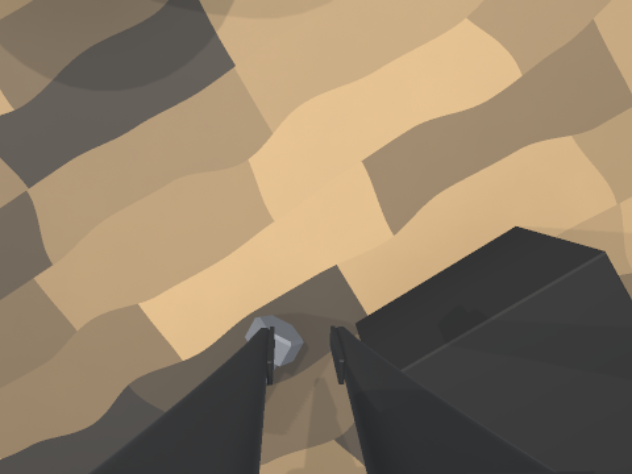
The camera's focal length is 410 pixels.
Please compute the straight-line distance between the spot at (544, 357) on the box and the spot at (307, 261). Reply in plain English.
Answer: Approximately 115 millimeters.
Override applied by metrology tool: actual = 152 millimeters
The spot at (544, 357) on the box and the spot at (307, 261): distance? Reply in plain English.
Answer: You said it's 152 millimeters.
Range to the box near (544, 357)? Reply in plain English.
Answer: The depth is 214 millimeters.
